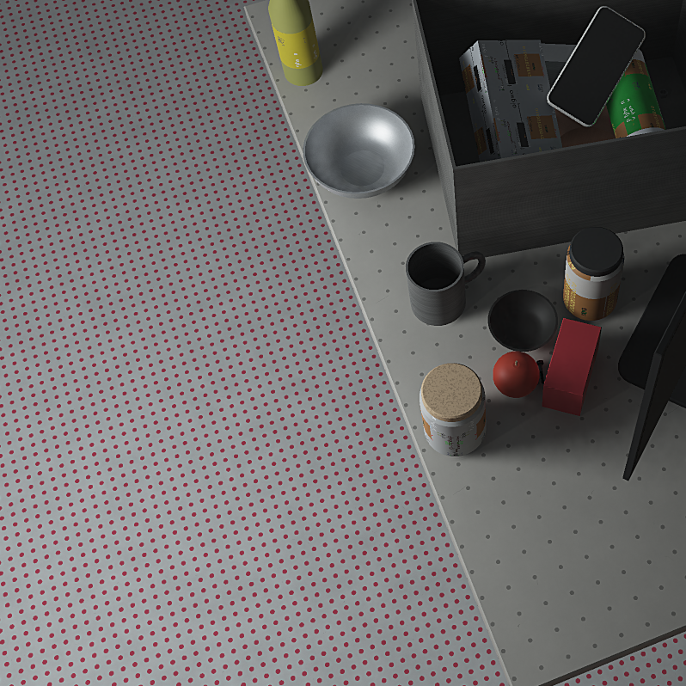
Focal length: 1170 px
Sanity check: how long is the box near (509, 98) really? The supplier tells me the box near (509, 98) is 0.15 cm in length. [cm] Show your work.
0.15 cm can't be right, so I'll go by the picture.
Depth ≈ 153.3 cm
Endpoints: (498, 41), (521, 153)
Apparent span = √((521 - 498)² + (153 - 41)²) = 114 px
Physical span = depth · apparent span / focal length = 153.3 · 114 / 1170 = 14.9 cm
